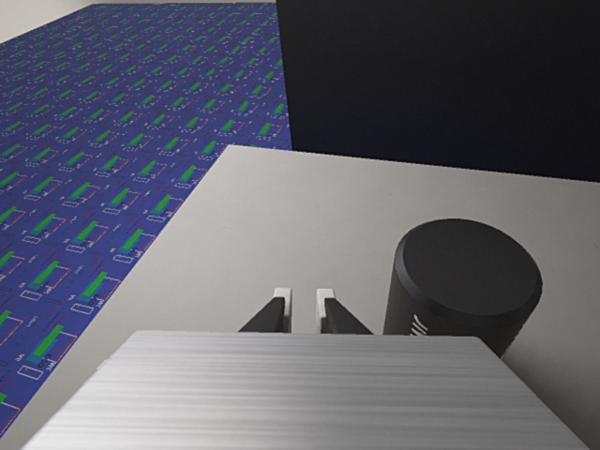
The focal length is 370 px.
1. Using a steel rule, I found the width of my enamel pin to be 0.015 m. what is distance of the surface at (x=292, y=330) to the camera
0.298 m
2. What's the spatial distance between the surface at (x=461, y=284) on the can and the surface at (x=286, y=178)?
0.288 m
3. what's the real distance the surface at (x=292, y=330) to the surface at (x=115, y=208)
1.789 m
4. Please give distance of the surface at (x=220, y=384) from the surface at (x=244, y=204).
0.35 m
